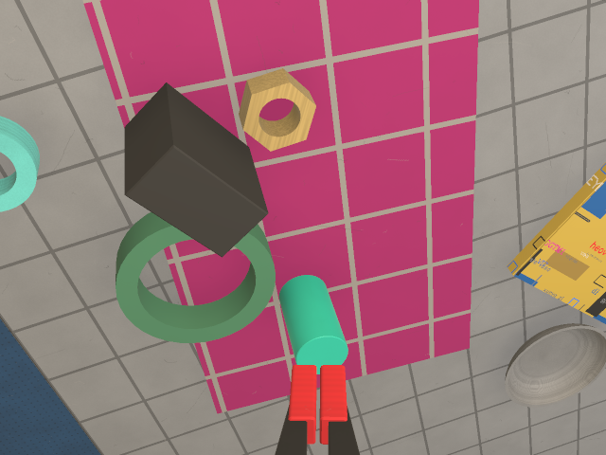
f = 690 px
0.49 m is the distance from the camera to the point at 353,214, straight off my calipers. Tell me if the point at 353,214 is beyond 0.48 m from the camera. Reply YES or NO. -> YES
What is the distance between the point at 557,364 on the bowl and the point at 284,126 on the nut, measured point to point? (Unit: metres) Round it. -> roughly 0.38 m
